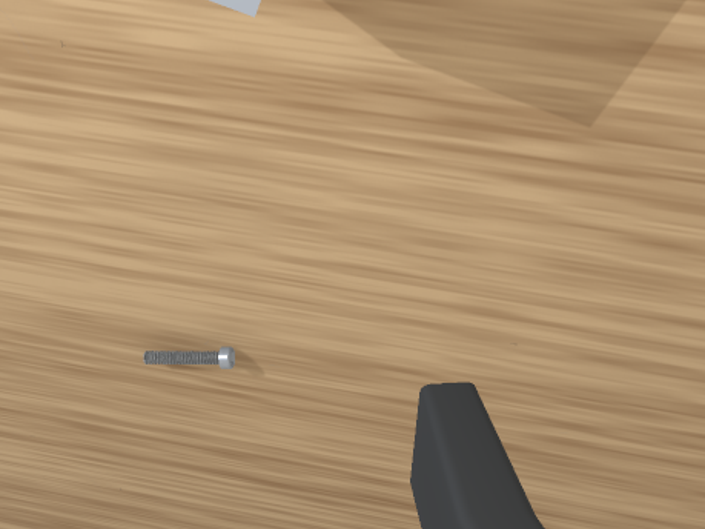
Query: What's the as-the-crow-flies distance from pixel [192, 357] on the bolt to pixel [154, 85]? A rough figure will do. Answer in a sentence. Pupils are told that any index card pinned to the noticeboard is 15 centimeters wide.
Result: A straight line from pixel [192, 357] on the bolt to pixel [154, 85] would be 14 centimeters long.
